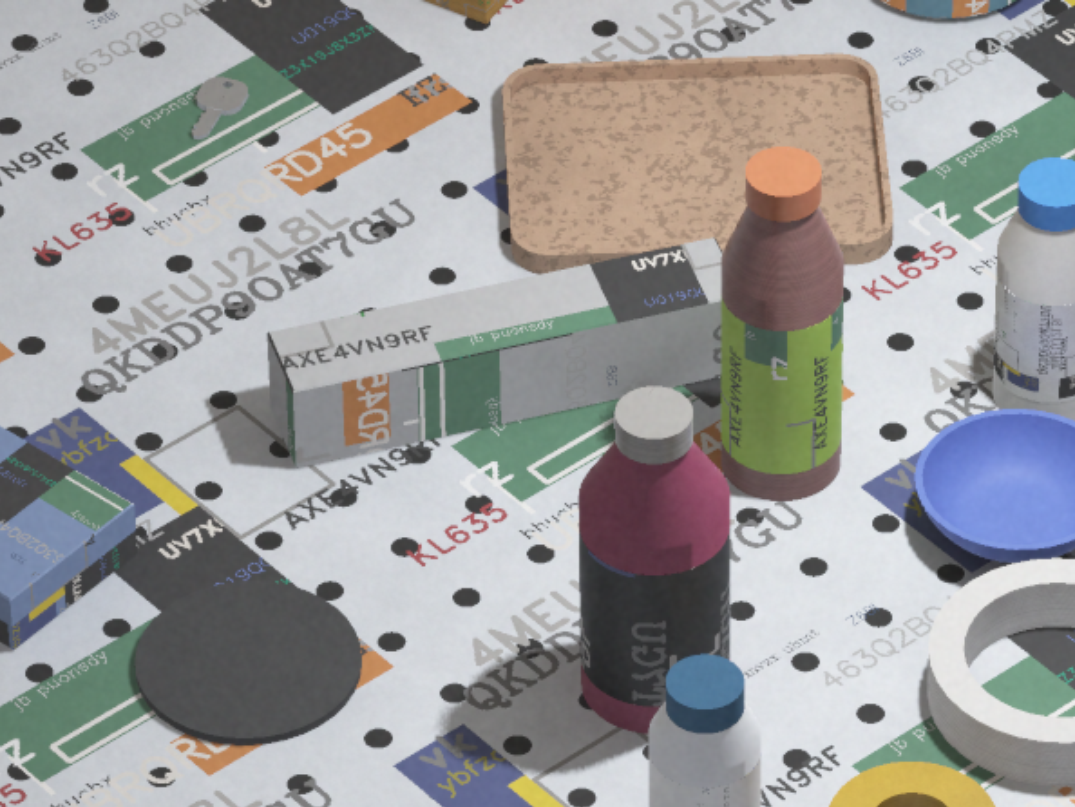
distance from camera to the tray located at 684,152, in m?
3.58 m
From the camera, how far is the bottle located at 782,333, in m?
3.37 m
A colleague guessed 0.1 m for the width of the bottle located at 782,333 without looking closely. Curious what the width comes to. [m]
0.05 m
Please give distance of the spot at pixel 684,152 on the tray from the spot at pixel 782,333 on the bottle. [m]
0.23 m
